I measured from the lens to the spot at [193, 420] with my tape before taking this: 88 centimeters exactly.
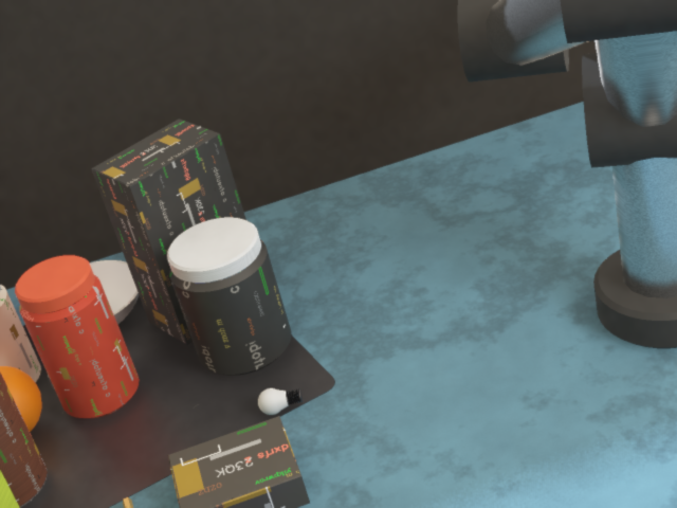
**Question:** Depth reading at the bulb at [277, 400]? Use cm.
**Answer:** approximately 86 centimeters

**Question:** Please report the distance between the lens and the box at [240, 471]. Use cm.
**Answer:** approximately 78 centimeters

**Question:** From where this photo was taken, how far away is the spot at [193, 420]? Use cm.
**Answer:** 88 centimeters

